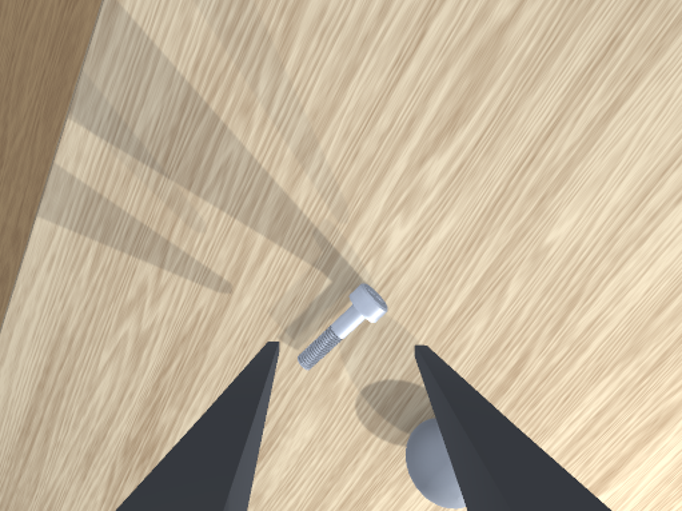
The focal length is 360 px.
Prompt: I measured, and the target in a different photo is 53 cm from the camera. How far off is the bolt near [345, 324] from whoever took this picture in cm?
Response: About 18.5 cm from the camera.

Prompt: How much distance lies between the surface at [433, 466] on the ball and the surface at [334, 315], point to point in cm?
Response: Roughly 9 cm.

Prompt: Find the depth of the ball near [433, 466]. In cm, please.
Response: 19.2 cm or so.

